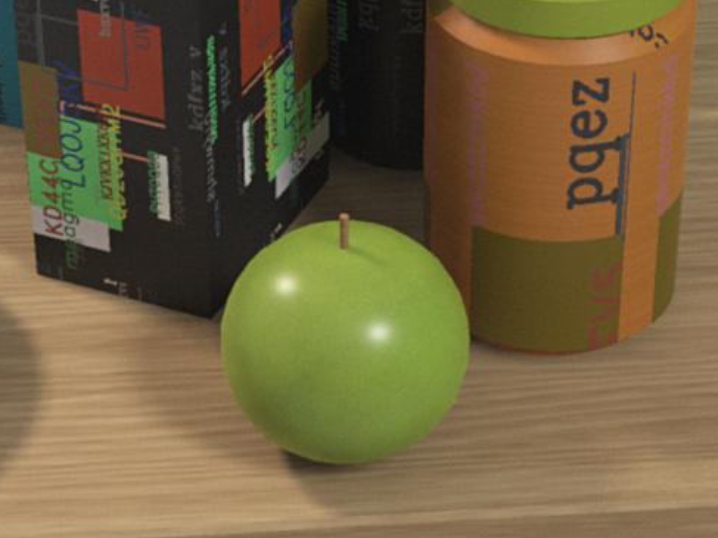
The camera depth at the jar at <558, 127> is 74 centimetres.
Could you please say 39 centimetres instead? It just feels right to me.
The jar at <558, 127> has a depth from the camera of 74 centimetres.
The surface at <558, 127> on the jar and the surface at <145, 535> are 16 centimetres apart.
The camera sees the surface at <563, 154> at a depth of 74 centimetres.
